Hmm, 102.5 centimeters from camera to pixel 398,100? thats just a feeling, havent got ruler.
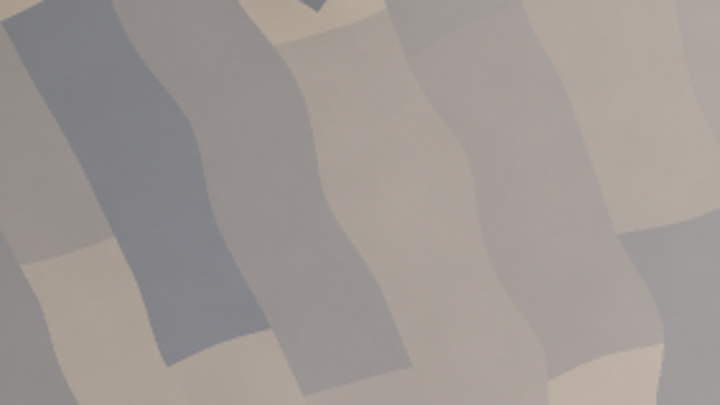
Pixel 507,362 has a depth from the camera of 31.5 centimeters.
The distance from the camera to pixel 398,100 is 28.1 centimeters.
